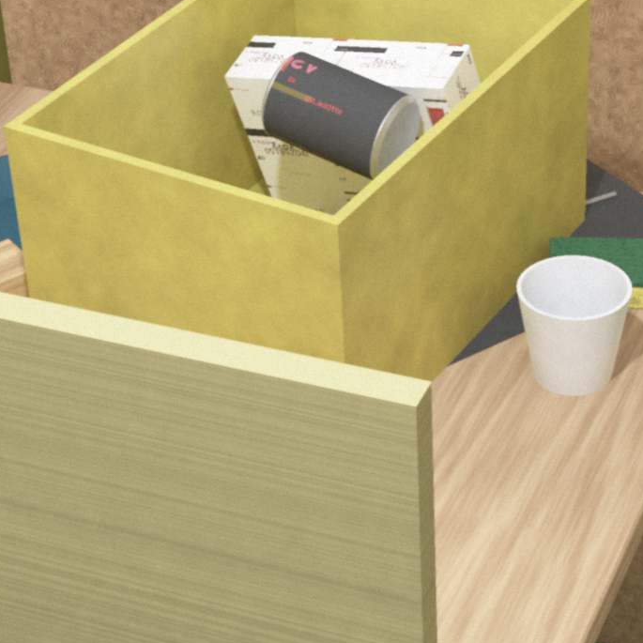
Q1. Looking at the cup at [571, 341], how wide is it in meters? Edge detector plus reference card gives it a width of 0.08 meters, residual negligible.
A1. 0.08 meters

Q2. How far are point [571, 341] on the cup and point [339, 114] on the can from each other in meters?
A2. 0.26 meters

